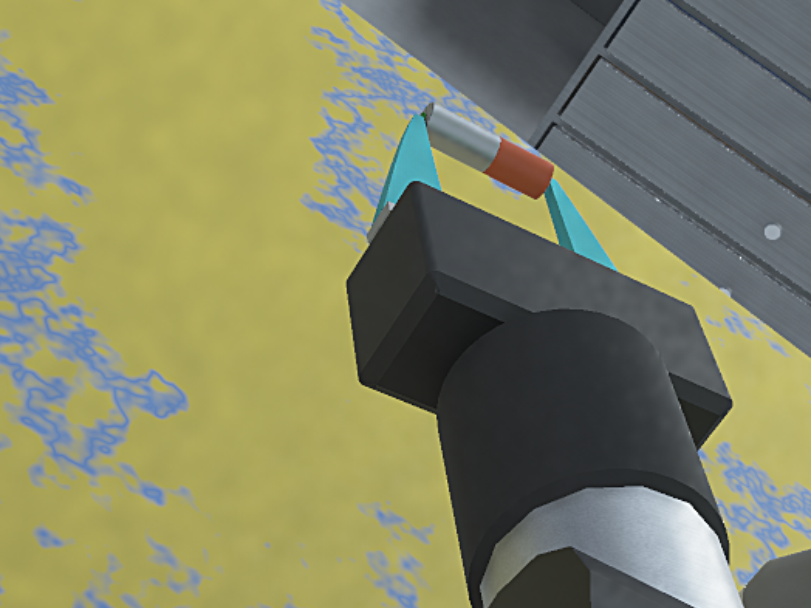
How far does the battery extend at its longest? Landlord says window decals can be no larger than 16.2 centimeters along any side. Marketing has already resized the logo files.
around 5 centimeters
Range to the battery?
around 63.9 centimeters
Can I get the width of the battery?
around 1.4 centimeters
